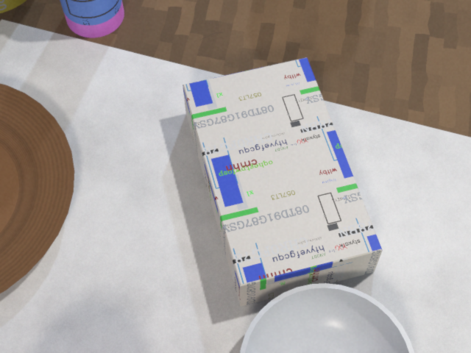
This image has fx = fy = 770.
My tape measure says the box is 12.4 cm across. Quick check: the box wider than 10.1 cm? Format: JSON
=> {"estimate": true}
